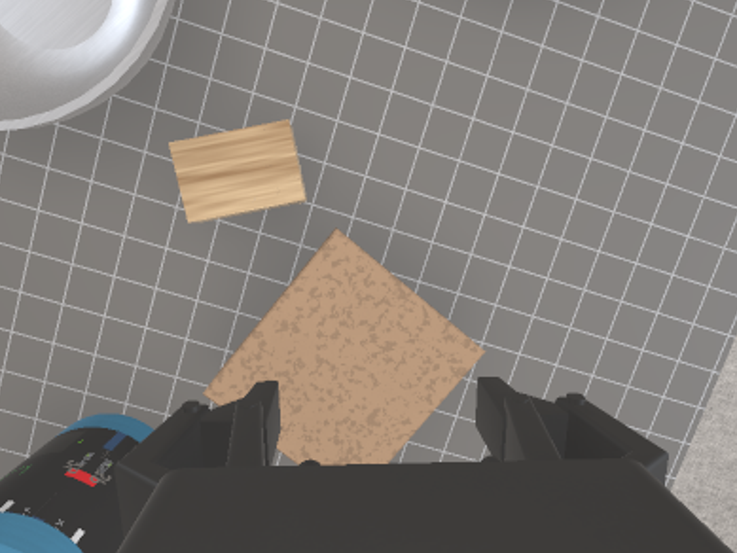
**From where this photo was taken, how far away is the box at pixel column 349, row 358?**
approximately 7.3 in

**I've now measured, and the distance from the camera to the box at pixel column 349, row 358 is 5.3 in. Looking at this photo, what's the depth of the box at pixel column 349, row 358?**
5.3 in

